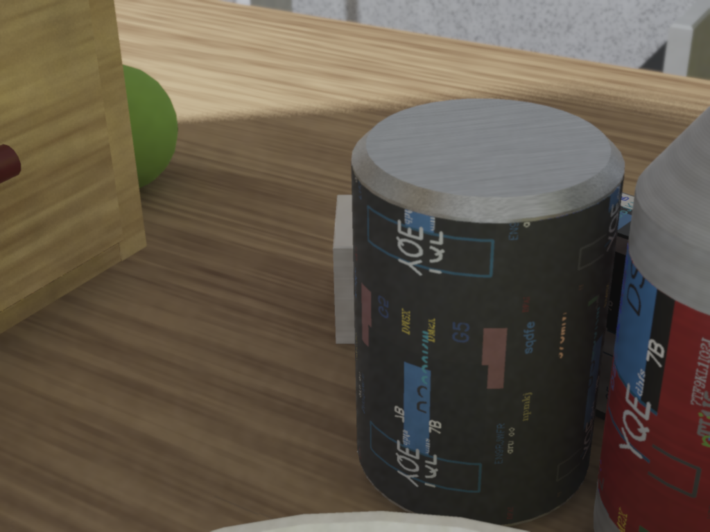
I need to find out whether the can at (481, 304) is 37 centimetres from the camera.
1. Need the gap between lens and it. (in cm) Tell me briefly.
Close to 27.2 centimetres.
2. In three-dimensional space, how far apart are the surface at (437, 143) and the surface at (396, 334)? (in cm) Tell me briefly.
My estimate is 5.3 centimetres.
